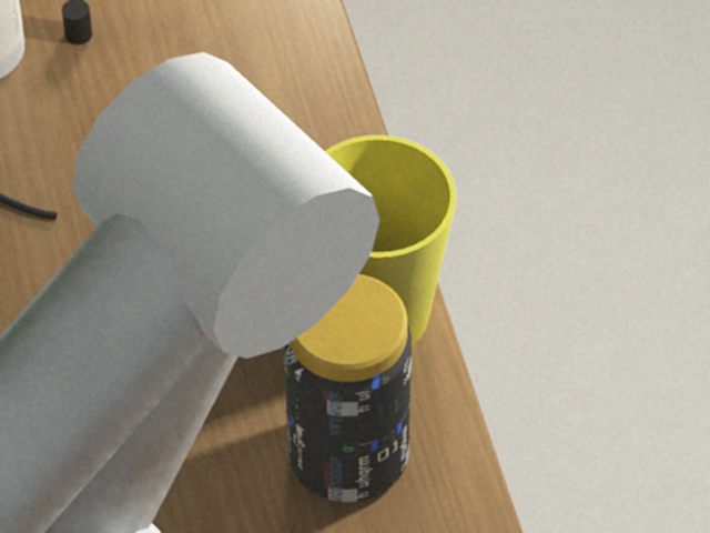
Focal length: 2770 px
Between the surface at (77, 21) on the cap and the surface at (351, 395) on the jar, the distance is 396mm.
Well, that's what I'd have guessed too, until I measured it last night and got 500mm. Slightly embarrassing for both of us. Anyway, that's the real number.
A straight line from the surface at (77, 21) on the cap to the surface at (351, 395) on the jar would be 500mm long.
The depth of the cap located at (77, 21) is 2195mm.
